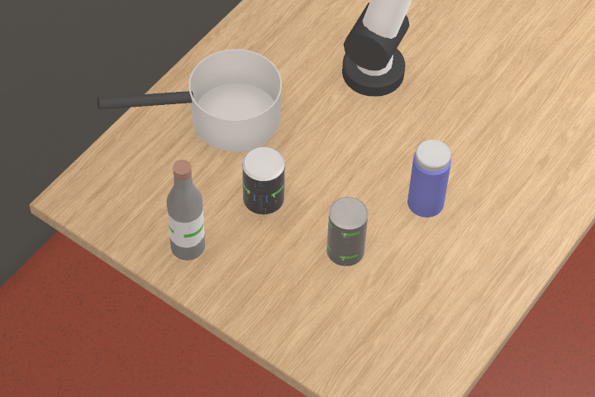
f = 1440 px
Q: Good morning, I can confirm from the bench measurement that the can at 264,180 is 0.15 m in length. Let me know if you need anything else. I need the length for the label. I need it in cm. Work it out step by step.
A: True size = 15.0 cm (your figure)
There's nothing to calculate: the length is 15.0 cm.
